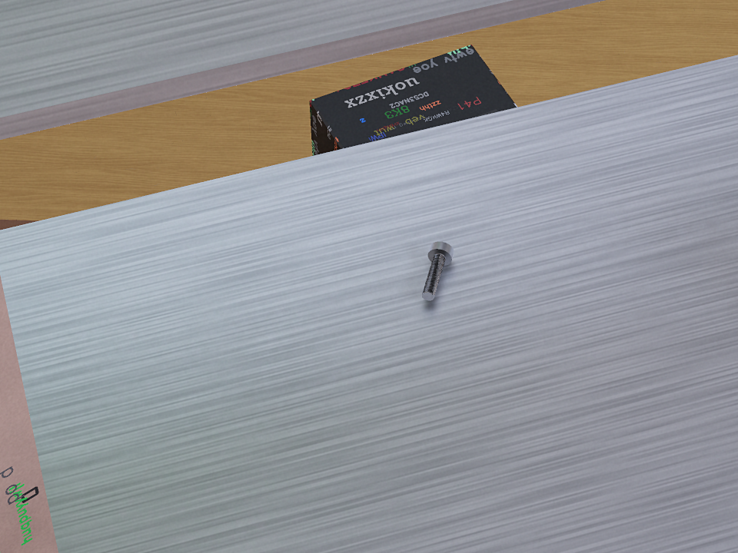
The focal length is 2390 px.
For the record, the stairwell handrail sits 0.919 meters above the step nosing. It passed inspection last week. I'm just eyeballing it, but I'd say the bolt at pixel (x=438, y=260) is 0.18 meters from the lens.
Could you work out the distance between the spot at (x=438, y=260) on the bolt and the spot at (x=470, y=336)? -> 0.028 meters
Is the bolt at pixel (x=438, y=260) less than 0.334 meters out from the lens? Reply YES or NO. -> NO
